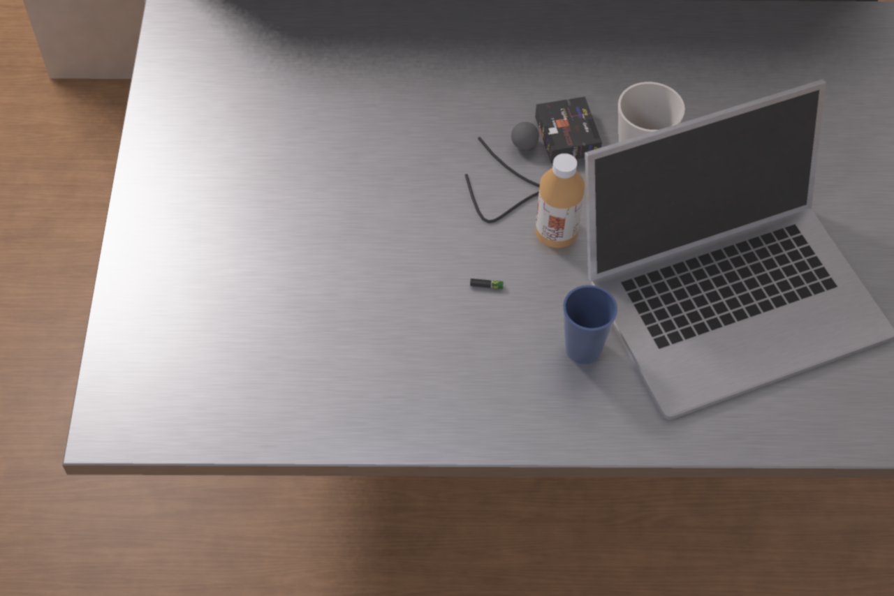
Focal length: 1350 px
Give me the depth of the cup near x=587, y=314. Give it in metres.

roughly 1.71 m

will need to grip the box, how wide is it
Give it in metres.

roughly 0.08 m

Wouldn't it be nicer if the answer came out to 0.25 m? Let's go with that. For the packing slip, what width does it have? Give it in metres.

roughly 0.08 m

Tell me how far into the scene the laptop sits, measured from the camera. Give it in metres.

roughly 1.8 m

